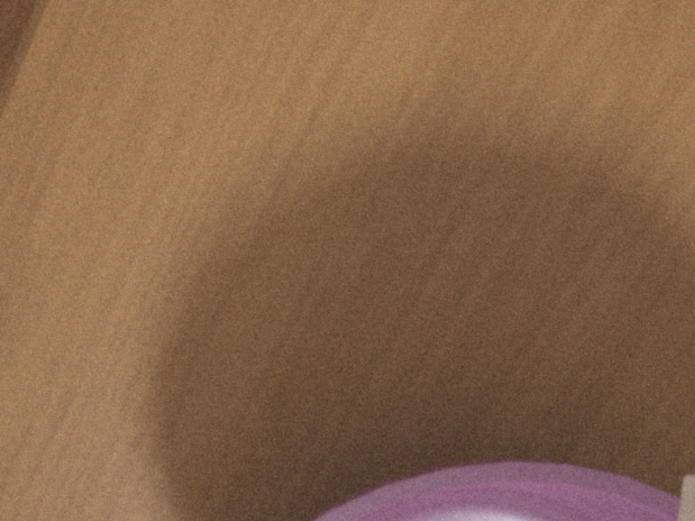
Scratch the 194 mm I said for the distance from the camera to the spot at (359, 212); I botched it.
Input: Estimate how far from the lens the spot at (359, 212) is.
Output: 146 mm
